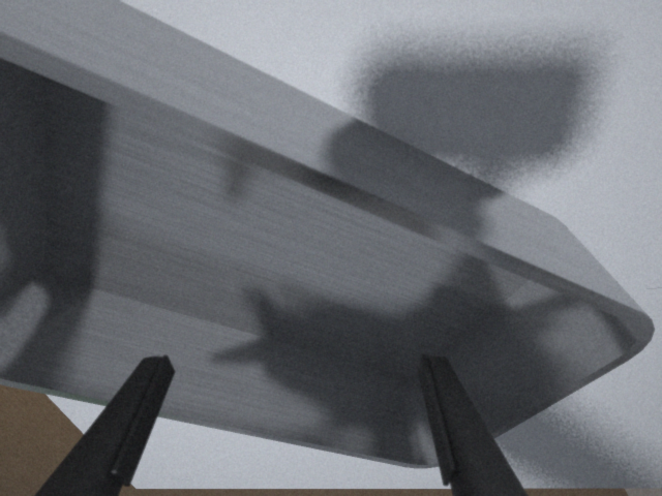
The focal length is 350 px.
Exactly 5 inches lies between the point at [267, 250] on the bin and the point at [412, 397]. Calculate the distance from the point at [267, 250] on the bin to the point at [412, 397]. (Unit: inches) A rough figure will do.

According to the information above, 5 inches.

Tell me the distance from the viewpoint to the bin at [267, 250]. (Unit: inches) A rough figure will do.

Depth: 6 inches.

